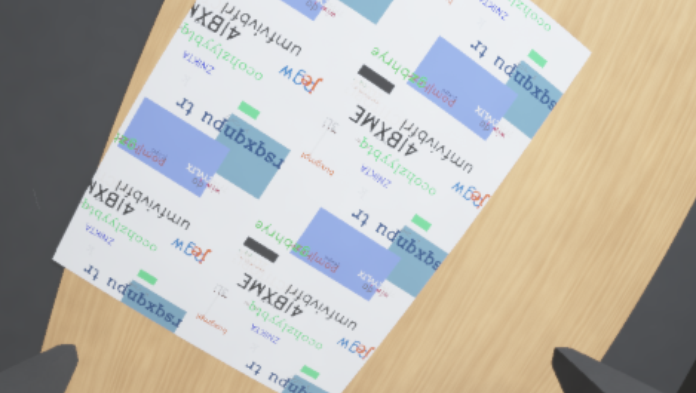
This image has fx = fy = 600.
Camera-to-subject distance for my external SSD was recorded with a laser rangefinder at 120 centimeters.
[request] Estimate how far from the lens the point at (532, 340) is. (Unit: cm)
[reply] 39.1
